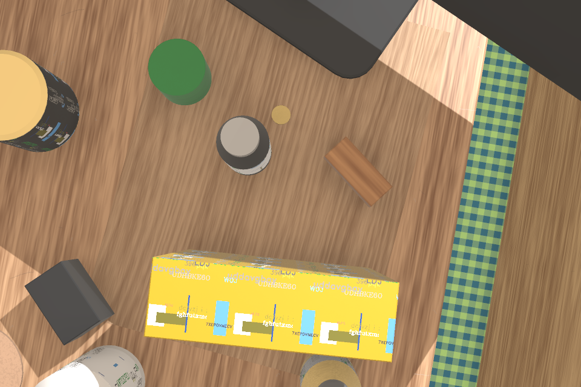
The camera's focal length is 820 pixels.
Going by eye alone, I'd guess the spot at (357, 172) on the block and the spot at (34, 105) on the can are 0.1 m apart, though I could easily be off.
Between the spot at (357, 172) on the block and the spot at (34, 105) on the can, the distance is 0.29 m.
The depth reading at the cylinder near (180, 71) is 0.71 m.
